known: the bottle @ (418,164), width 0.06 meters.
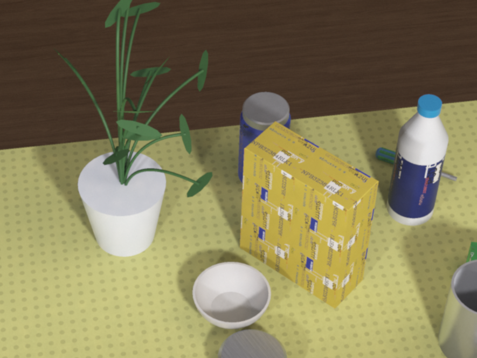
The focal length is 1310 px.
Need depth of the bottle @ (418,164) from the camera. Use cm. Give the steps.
Actual size = 6.0 cm (as stated)
Opposite edges: (395, 155), (443, 164)
Apparent size = √((443 − 395)² + (164 − 155)²) = 49 px
Distance = focal length × actual size ÷ apparent size = 1310 × 6.0 ÷ 49 = 160.4 cm
